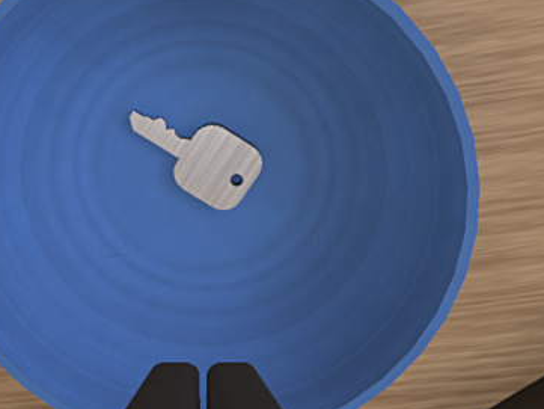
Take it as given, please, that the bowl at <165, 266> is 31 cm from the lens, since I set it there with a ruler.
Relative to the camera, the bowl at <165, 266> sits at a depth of 31 cm.
